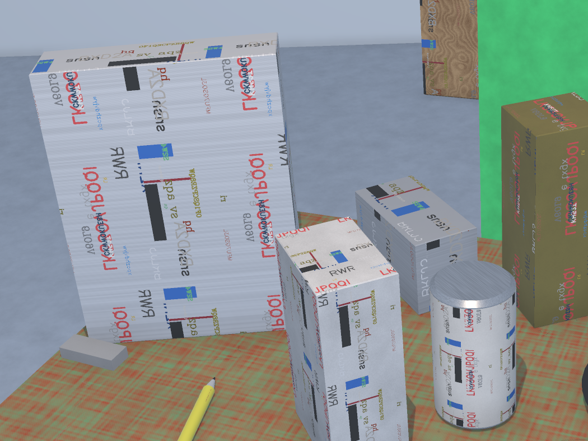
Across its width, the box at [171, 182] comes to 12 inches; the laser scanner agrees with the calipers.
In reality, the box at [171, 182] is 12 inches wide.
